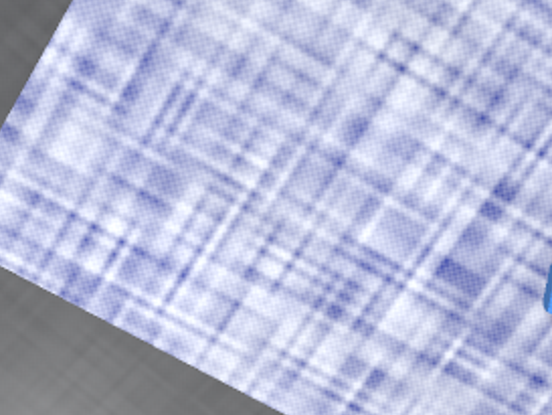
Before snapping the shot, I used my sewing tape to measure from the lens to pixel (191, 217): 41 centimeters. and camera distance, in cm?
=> 41
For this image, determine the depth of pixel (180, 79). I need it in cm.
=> 39.3
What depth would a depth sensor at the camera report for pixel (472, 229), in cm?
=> 41.6
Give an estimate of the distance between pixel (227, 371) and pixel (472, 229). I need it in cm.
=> 10
